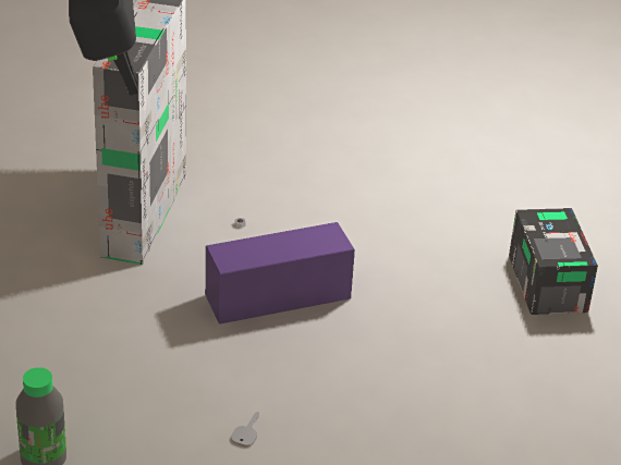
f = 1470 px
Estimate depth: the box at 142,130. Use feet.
5.6 feet.
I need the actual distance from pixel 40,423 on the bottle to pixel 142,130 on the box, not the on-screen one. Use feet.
1.3 feet.
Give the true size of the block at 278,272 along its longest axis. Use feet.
0.6 feet.
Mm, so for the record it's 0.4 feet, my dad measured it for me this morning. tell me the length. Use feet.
0.4 feet.
